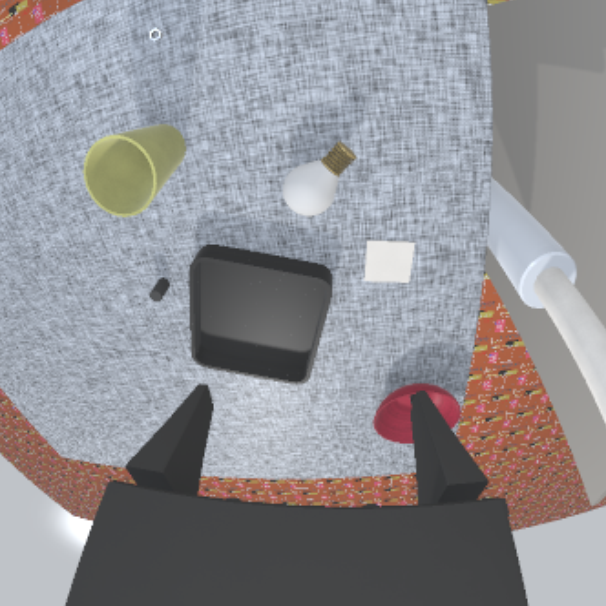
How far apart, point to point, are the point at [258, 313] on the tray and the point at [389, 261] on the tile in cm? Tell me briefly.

I'd say 18.8 centimeters.

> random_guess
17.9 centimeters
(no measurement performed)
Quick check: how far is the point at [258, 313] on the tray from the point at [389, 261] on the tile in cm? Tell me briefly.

About 18.8 centimeters apart.

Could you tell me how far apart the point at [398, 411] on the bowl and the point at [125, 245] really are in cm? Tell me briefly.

Roughly 50.2 centimeters.

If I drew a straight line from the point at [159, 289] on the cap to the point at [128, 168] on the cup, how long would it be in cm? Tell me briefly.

Straight line: 16.8 centimeters.

